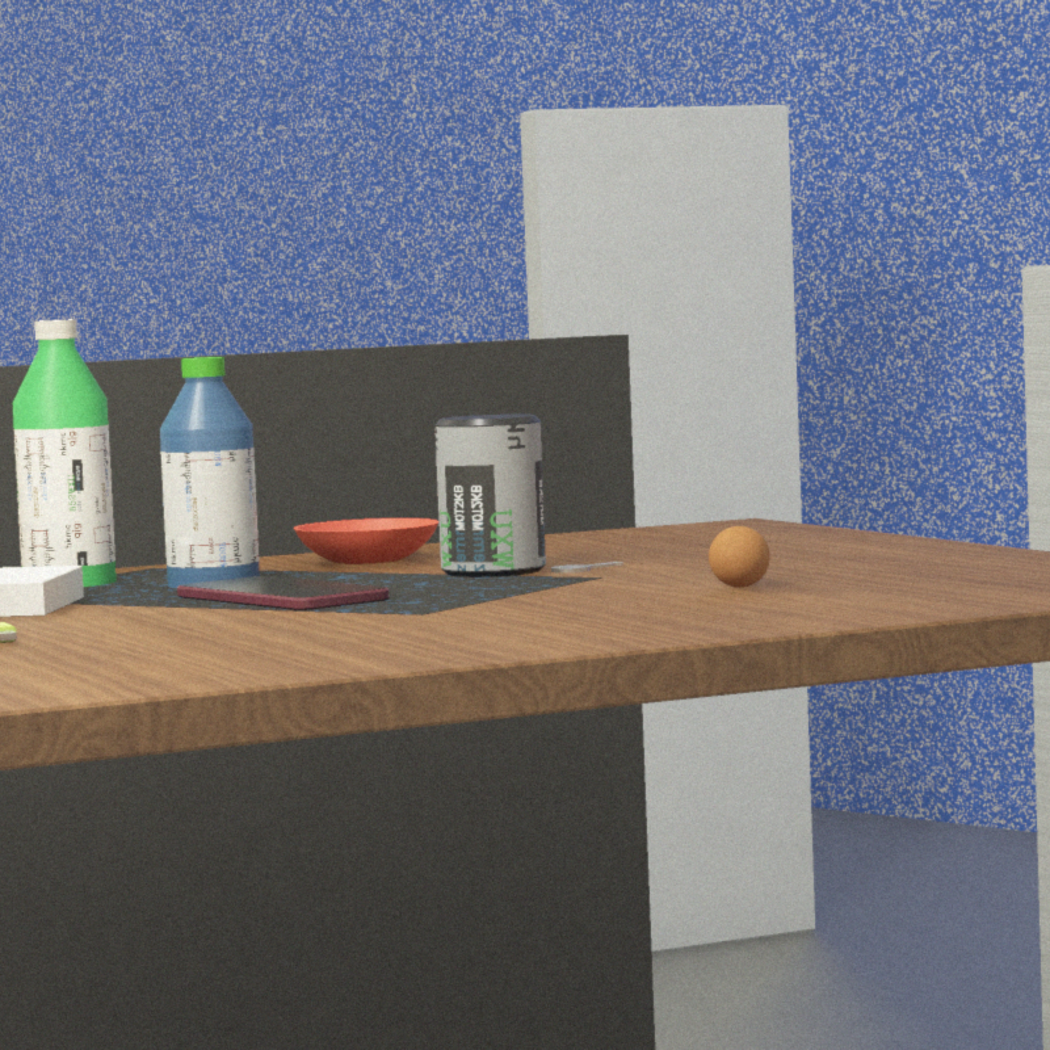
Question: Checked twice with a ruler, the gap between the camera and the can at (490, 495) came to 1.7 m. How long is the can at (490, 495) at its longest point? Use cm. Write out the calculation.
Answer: Distance: about 170.0 cm, as given
Edge pixels: (487, 414), (494, 574)
Apparent size = sqrt((494 - 487)^2 + (574 - 414)^2) = 160 px
Focal length: about 2990 px
Actual size = distance * apparent size / focal length = 170.0 * 160 / 2990 = 9.1 cm
